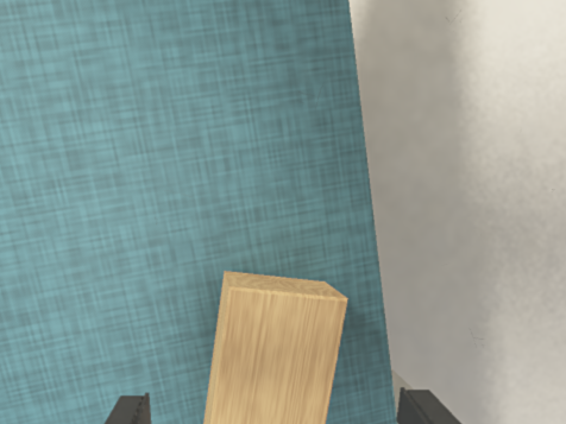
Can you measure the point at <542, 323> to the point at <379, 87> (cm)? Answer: 27.4
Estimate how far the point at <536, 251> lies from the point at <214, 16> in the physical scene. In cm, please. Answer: 25
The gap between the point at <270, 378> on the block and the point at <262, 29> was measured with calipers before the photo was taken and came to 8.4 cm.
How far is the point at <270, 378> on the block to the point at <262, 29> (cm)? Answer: 8.4
